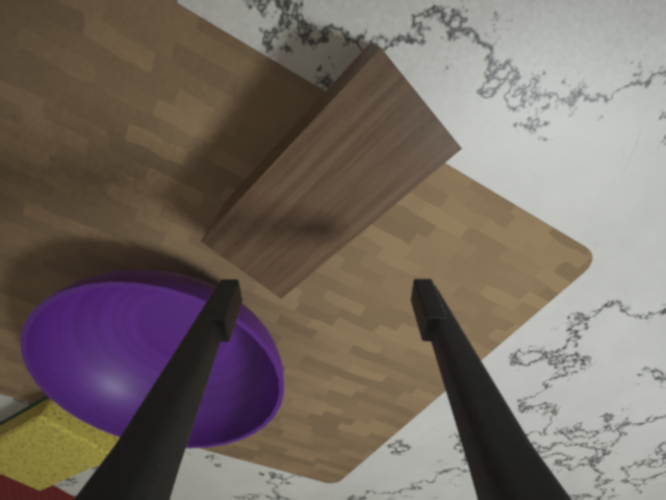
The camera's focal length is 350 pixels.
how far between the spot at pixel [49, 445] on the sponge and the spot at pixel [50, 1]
31.7 cm.
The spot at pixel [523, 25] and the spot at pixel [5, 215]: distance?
28.5 cm.
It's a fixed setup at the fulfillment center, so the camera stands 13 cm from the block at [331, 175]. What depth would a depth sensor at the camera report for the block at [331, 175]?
13 cm.
